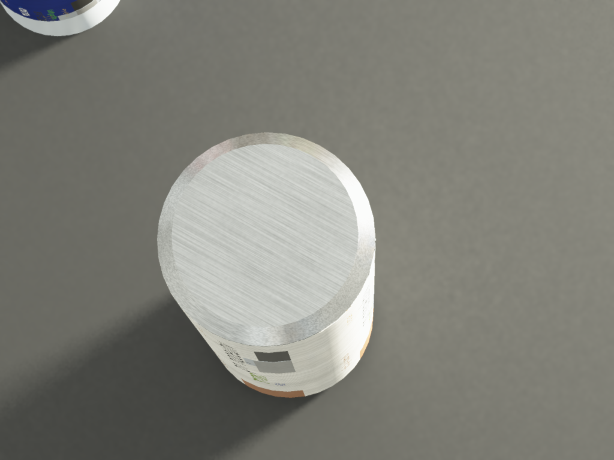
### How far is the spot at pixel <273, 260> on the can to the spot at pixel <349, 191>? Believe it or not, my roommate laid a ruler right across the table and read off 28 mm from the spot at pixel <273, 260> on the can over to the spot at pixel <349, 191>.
28 mm

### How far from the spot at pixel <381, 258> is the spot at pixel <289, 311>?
approximately 159 mm

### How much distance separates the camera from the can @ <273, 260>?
approximately 416 mm

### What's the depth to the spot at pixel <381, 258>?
approximately 568 mm

